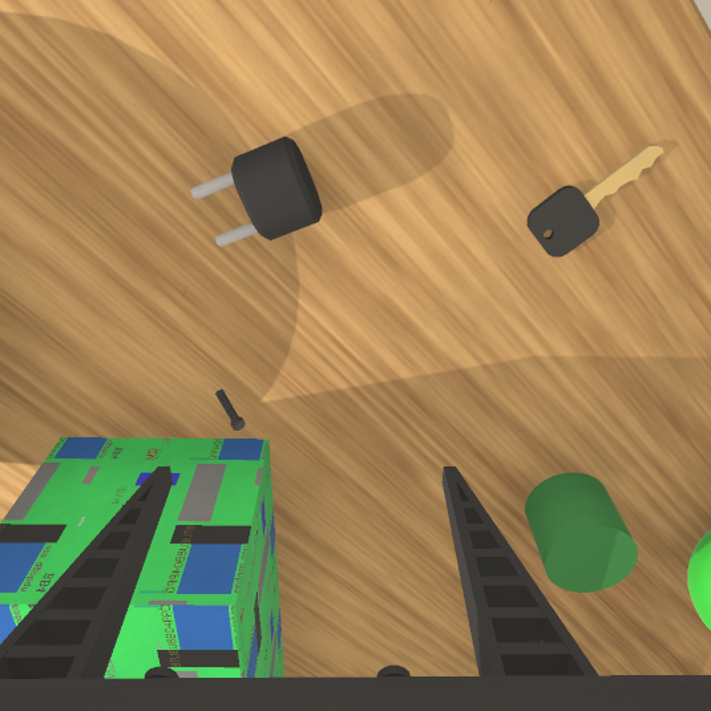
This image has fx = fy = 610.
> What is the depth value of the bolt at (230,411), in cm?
27.5
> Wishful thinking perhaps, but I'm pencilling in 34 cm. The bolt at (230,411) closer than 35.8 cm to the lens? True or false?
True.
